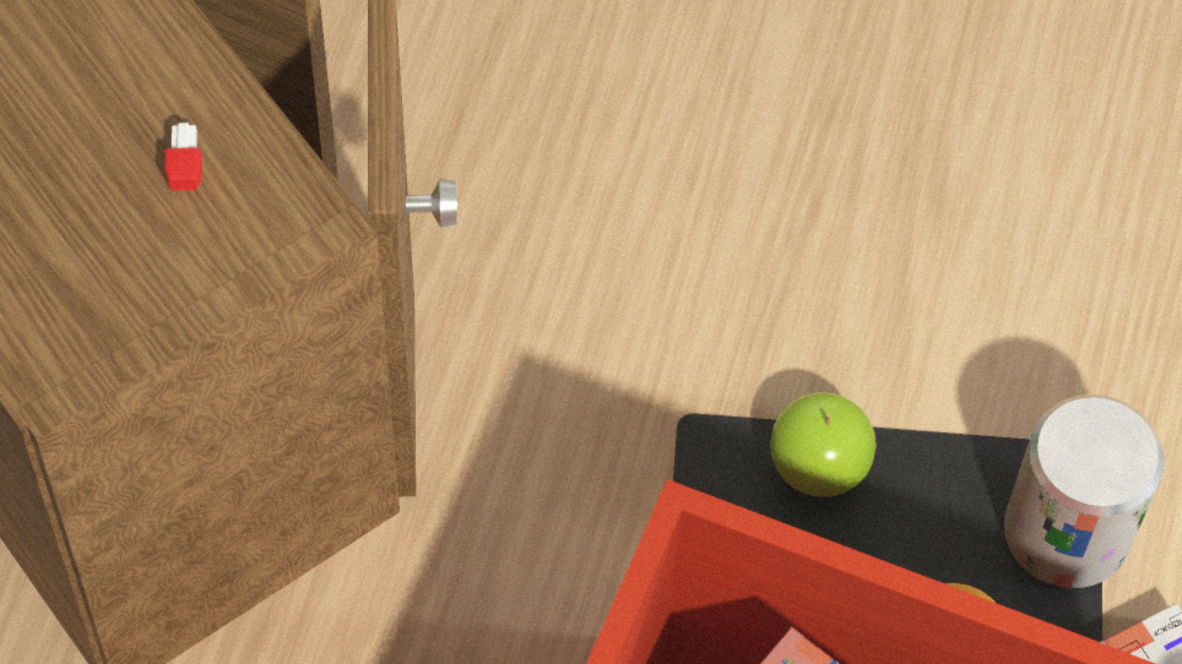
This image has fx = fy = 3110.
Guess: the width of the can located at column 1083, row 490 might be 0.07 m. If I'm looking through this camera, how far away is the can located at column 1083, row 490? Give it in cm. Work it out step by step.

Physical size: about 7.1 cm
Edge pixels: (1020, 470), (1145, 512)
Size in pixels = sqrt((1145 - 1020)^2 + (512 - 470)^2) = 132 px
Distance from the camera = focal length * physical size / size in pixels = 3110 * 7.1 / 132 = 167.3 cm
